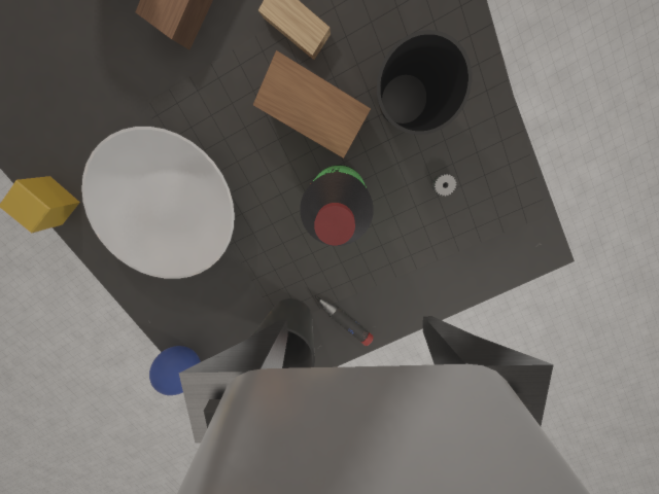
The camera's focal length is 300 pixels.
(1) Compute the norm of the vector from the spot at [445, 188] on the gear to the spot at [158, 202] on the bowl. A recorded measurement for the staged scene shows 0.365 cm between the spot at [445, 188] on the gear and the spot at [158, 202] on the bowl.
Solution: Roughly 0.365 m. The 0.365 cm figure must have the wrong number or unit.
